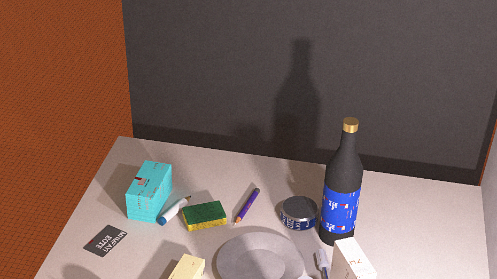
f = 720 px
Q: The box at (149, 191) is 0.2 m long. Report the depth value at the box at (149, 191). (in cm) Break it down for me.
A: Actual size: about 20.0 cm (your figure)
Endpoints: (134, 219), (162, 163)
Size in the image = sqrt((162 - 134)^2 + (219 - 163)^2) = 63 px
Distance from the camera = focal length * actual size / size in the image = 720 * 20.0 / 63 = 228.6 cm
